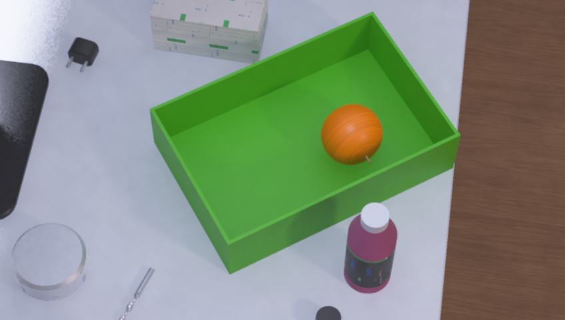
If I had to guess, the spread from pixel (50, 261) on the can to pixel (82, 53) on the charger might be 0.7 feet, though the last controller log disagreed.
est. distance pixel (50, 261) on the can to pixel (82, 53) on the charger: 1 foot
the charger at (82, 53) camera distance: 5.5 feet
